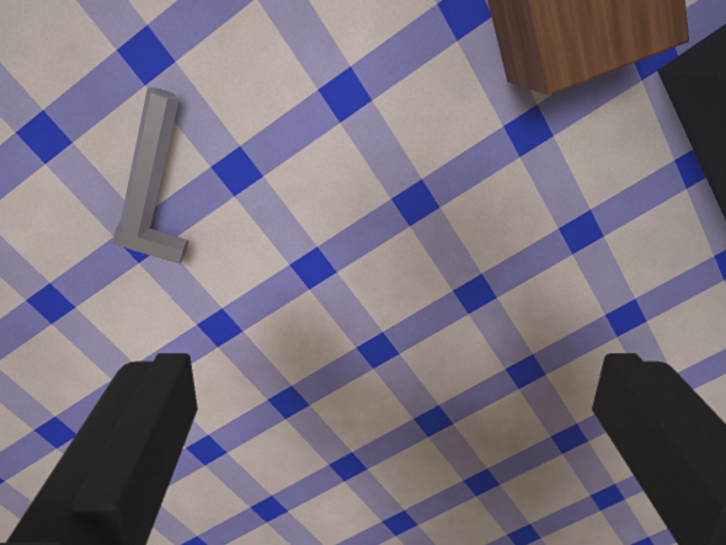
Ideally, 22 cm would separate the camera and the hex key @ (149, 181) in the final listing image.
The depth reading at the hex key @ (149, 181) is 16.9 cm.
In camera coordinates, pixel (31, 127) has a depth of 16.8 cm.
